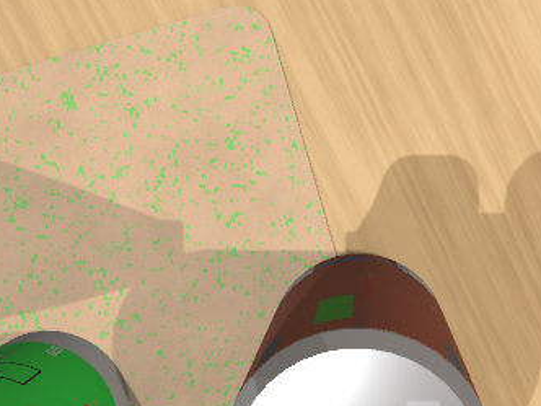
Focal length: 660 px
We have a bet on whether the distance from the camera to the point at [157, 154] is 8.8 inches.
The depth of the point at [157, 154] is 11.2 inches.
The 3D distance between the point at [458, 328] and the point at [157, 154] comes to 5.8 inches.
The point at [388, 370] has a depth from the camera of 6.7 inches.
